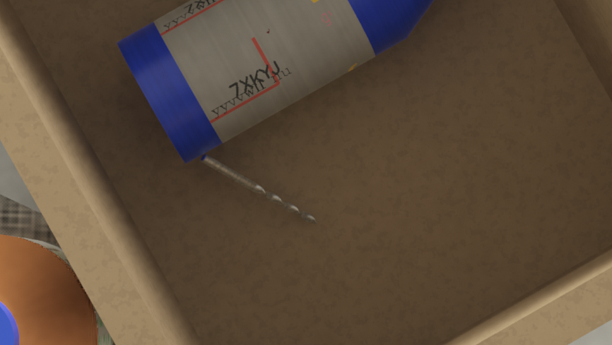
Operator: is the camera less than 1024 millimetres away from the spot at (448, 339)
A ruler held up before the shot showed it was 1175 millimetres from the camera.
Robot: no
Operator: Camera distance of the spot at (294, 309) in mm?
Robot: approx. 1199 millimetres
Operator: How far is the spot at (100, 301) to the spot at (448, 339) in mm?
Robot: approx. 231 millimetres
